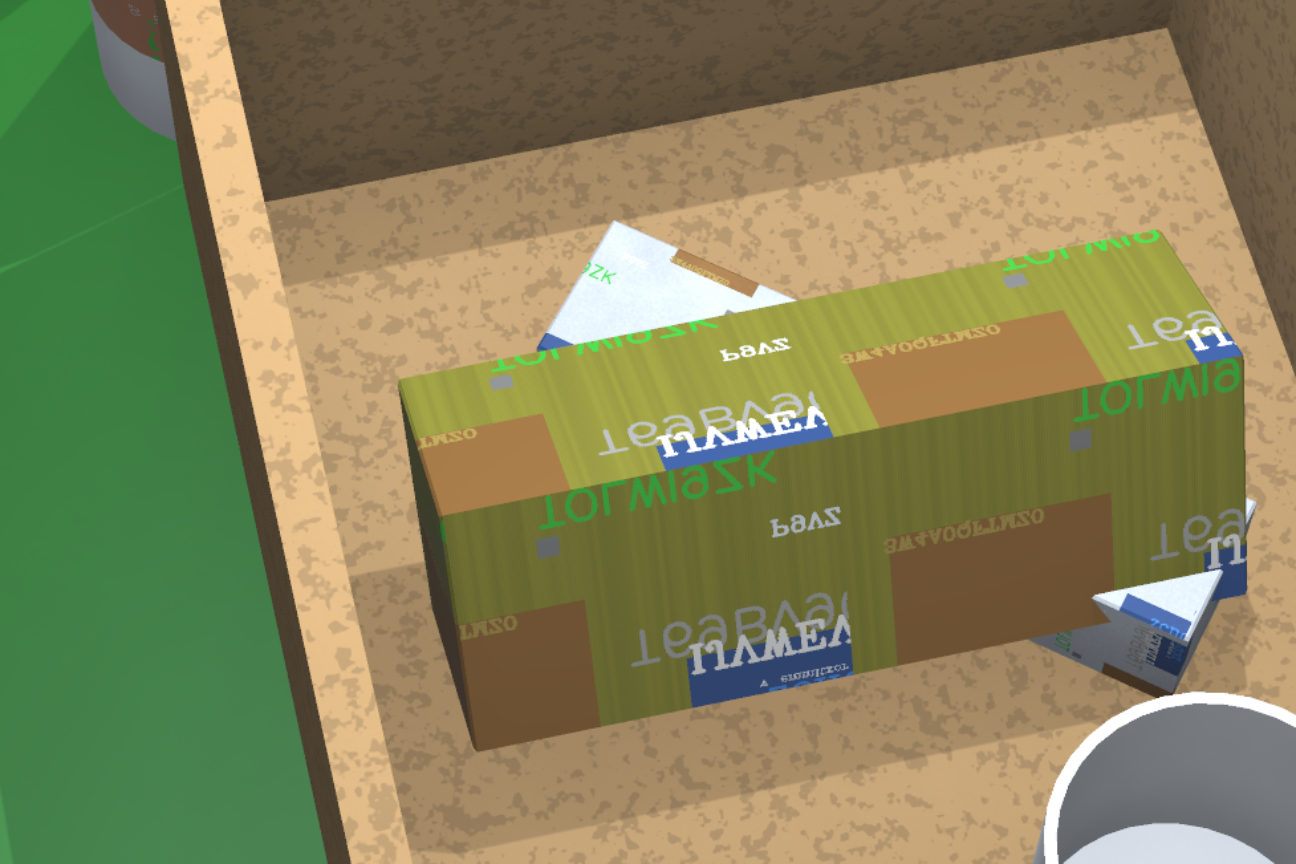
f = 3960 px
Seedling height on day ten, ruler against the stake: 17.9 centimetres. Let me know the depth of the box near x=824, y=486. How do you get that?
True span ≈ 9.7 cm
Edges: (802, 301), (874, 669)
Span in pixels = √((874 - 802)² + (669 - 301)²) = 375 px
Distance = focal length · true span / span in pixels = 3960 · 9.7 / 375 = 102.4 cm
